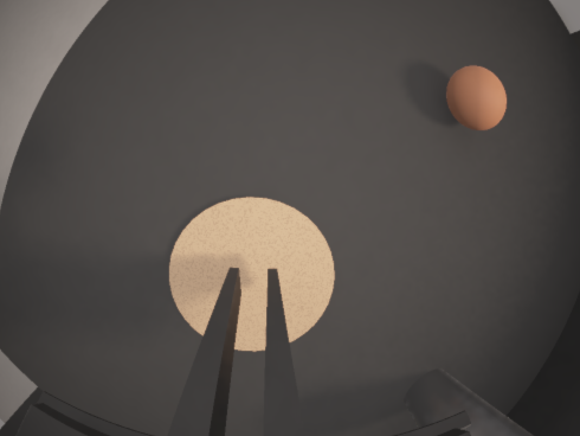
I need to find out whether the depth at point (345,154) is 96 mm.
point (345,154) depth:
132 mm
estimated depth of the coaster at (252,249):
127 mm
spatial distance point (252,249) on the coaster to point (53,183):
134 mm
